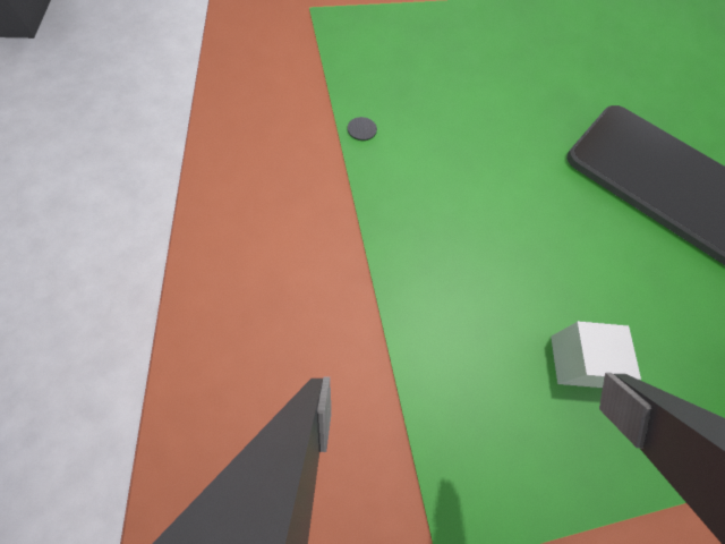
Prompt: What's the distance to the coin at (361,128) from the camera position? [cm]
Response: approximately 27.8cm

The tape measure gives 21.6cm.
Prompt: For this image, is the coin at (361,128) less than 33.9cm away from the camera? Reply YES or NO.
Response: YES

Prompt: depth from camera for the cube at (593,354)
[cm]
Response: approximately 15cm

